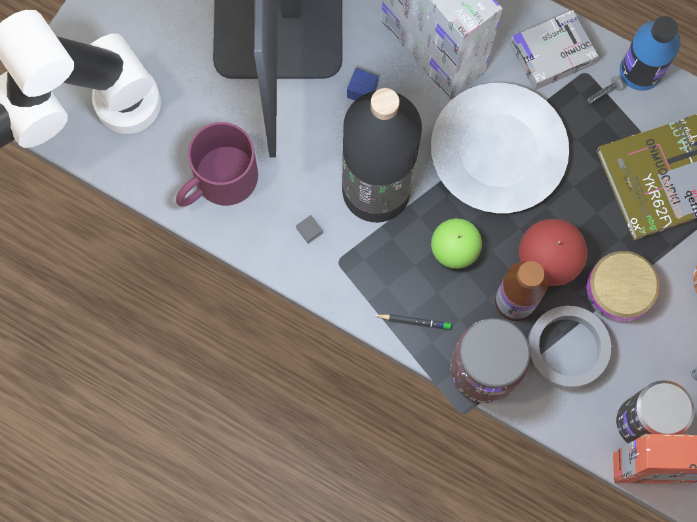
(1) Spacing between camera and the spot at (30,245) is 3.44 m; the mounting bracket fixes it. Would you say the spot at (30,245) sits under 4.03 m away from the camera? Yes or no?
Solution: yes
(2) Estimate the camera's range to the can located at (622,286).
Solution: 2.16 m
